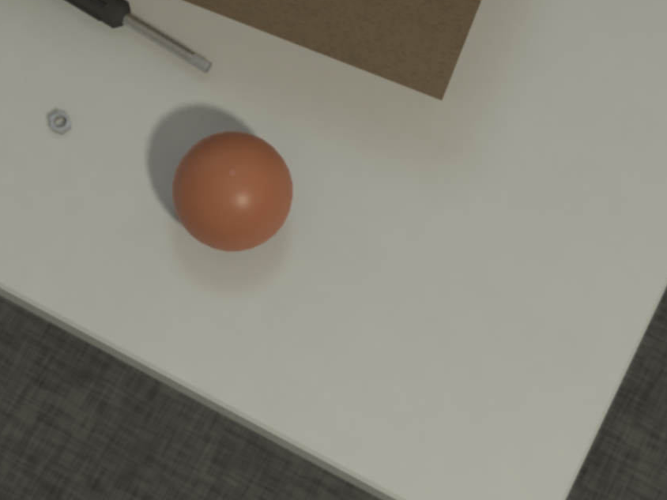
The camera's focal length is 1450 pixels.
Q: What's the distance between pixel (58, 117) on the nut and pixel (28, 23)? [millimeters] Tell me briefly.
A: 54 millimeters or so.
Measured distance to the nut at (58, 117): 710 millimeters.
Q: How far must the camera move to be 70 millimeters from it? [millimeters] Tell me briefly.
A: That comes to 640 millimeters.
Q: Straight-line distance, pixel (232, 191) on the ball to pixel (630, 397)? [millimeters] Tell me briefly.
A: 1050 millimeters
